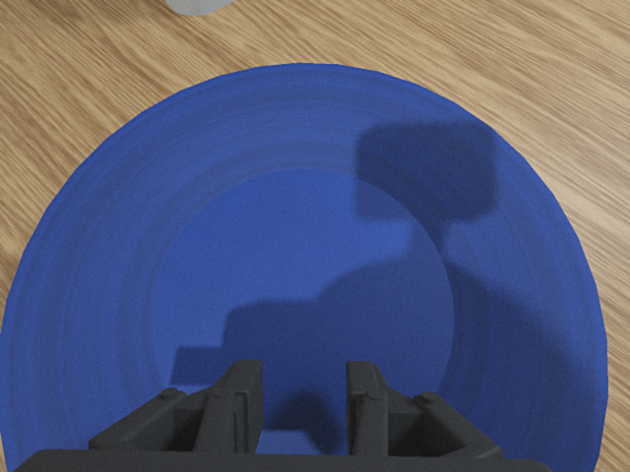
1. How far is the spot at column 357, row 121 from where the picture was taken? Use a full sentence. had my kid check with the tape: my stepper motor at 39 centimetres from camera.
The spot at column 357, row 121 has a depth from the camera of 17.5 centimetres.
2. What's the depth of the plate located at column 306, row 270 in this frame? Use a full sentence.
The range from the camera to the plate located at column 306, row 270 is 16 centimetres.
